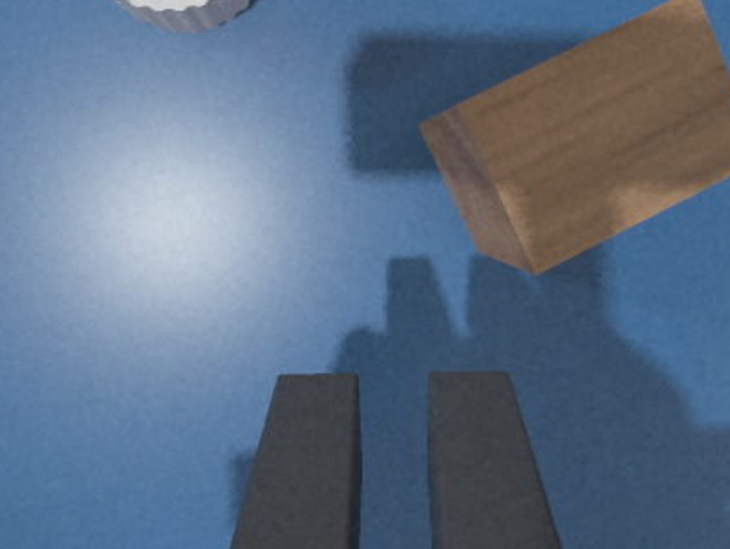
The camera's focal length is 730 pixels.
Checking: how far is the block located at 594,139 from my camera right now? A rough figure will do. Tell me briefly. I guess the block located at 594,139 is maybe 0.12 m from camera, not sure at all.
About 0.14 m.
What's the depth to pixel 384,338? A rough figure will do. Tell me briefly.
The depth is 0.19 m.
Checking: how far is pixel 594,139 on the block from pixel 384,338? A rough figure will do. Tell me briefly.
Approximately 0.08 m.
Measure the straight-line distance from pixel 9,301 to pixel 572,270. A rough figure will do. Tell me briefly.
roughly 0.14 m
